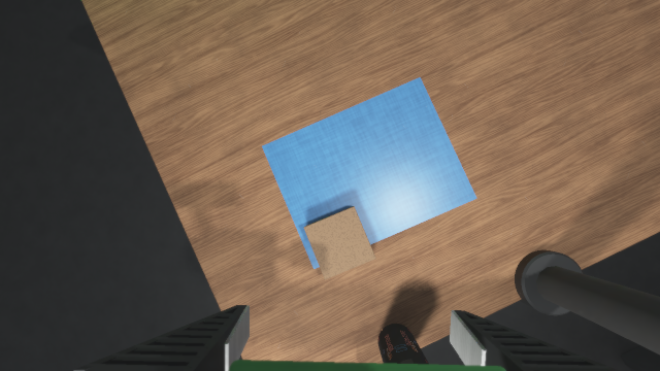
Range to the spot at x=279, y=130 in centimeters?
48.7 centimeters
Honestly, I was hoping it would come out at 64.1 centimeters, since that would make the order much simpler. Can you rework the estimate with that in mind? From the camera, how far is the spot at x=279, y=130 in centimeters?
48.7 centimeters
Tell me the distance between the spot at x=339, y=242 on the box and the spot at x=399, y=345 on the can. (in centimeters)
14.8 centimeters
